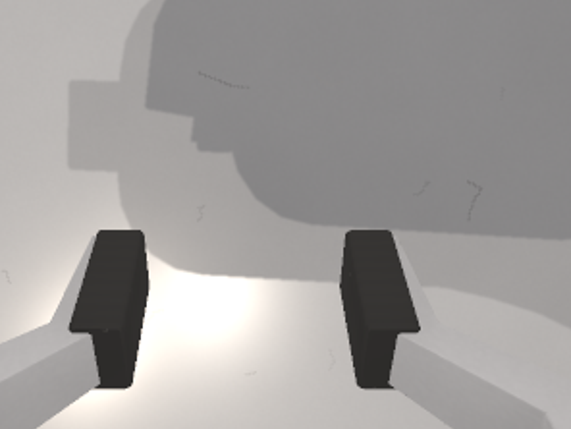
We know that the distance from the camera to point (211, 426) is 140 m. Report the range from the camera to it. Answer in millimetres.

I think there's been a mix-up: it looks like 140 millimeters, not 140 m.

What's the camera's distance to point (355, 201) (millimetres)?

126 millimeters.

